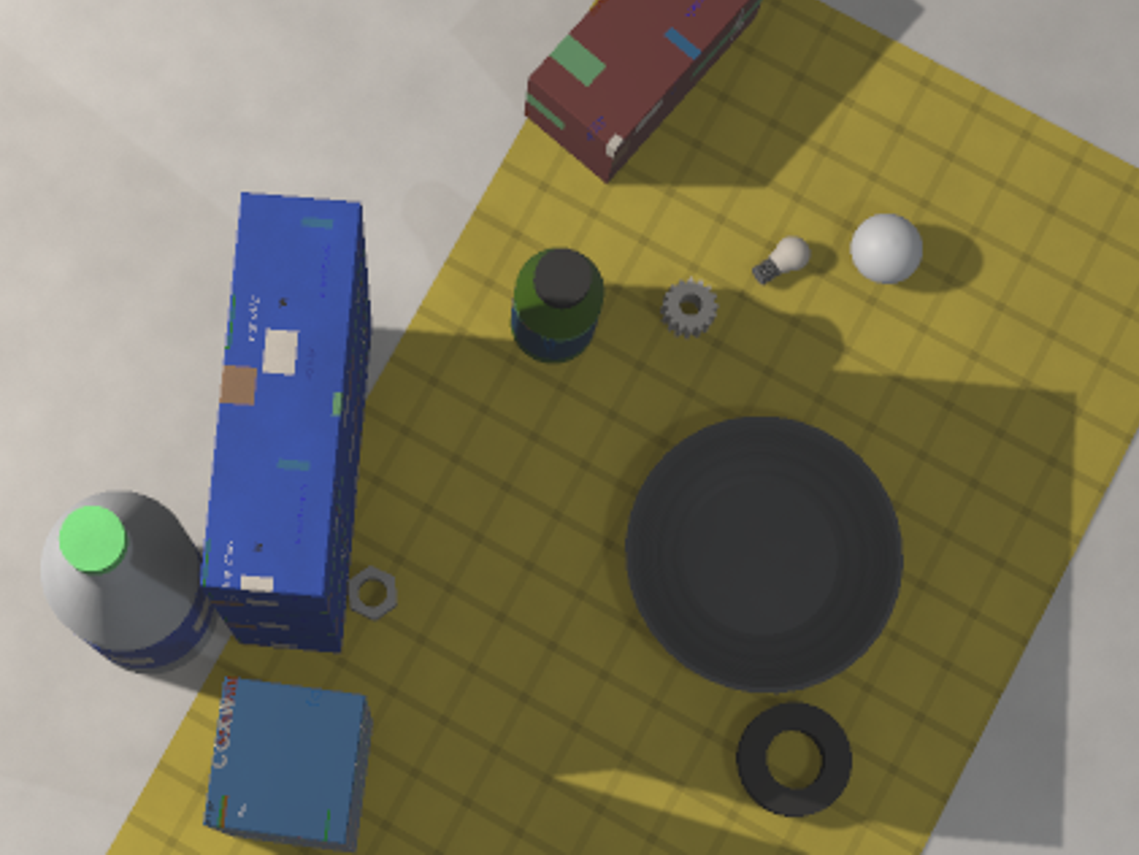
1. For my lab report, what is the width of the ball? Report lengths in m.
0.04 metres or so.
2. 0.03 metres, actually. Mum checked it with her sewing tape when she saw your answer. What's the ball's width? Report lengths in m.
0.03 metres
